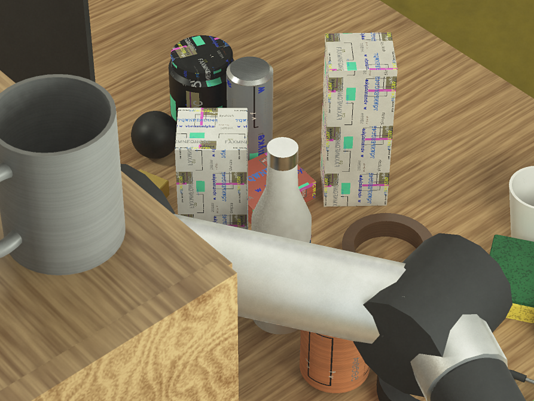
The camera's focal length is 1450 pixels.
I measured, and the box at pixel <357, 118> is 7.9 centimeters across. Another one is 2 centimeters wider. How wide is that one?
Going by the figure you gave, it's 9.9 centimeters.

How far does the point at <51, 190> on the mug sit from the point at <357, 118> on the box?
It comes to 77 centimeters.

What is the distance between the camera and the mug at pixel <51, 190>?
The camera is 86.9 centimeters from the mug at pixel <51, 190>.

